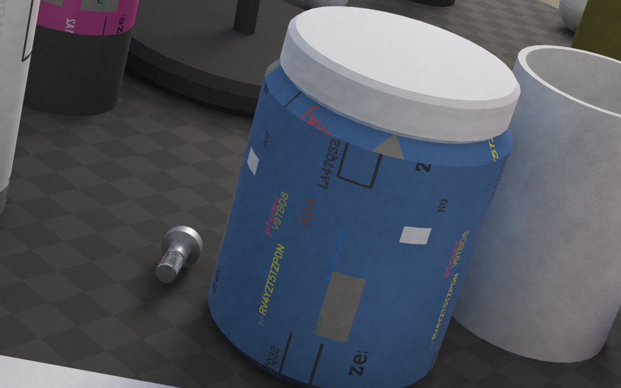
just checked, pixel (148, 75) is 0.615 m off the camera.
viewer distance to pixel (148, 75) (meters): 0.615
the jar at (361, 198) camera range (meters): 0.384
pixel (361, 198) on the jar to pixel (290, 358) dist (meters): 0.064
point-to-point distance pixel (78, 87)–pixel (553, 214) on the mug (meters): 0.227
